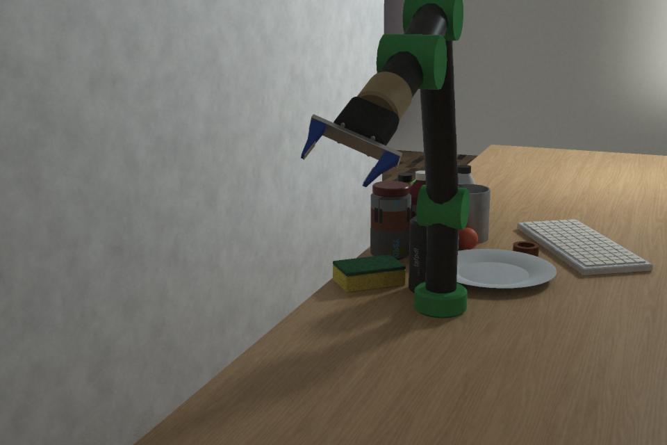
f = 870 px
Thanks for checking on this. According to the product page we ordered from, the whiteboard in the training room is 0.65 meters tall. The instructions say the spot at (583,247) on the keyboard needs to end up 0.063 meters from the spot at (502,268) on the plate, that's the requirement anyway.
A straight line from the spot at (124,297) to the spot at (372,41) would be 1.389 meters long.
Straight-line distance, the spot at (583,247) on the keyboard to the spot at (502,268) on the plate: 0.184 meters.
